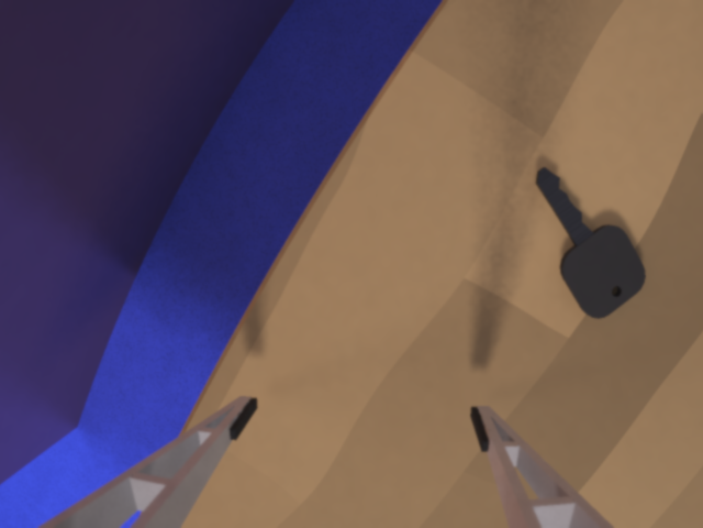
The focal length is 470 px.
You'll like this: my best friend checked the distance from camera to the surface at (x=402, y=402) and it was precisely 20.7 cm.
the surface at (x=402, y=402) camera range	20.7 cm.
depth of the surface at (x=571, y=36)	17.6 cm.
